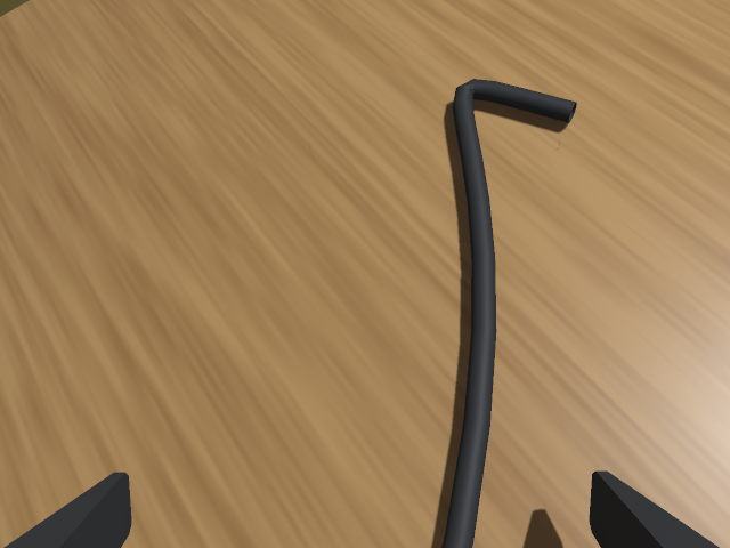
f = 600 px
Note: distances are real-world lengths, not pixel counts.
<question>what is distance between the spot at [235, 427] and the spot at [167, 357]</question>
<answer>Just about 3.2 centimeters.</answer>
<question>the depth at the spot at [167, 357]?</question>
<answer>17.7 centimeters from the camera.</answer>
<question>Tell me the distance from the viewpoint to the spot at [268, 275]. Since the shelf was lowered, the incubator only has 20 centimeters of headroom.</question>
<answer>Estimated at 18.4 centimeters.</answer>
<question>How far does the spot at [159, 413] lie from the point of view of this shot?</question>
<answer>About 16.8 centimeters from the camera.</answer>
